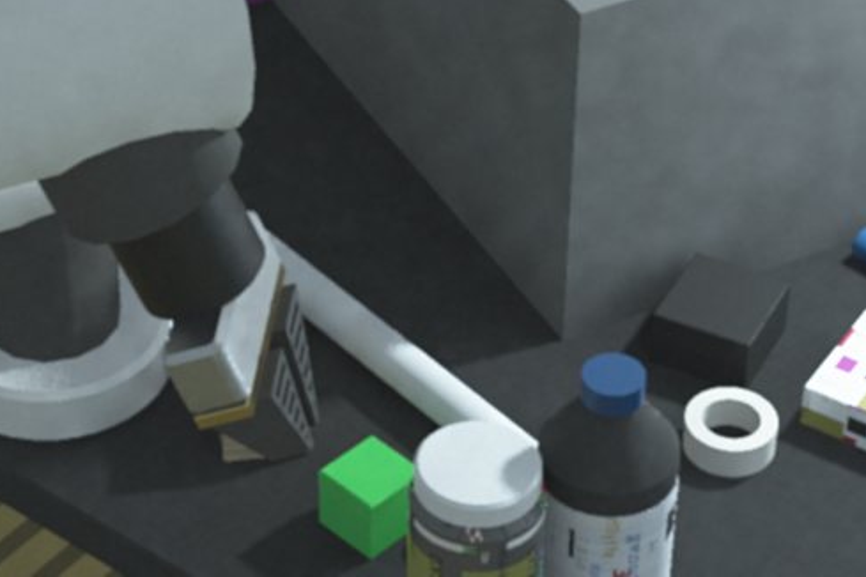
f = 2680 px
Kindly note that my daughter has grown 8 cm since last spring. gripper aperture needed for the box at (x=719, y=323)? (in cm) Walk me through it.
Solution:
Distance from the camera ≈ 147.3 cm
Endpoints: (661, 303), (775, 341)
Span in the image = √((775 − 661)² + (341 − 303)²) = 120 px
Actual span = distance from the camera × span in the image ÷ focal length = 147.3 × 120 ÷ 2680 = 6.6 cm
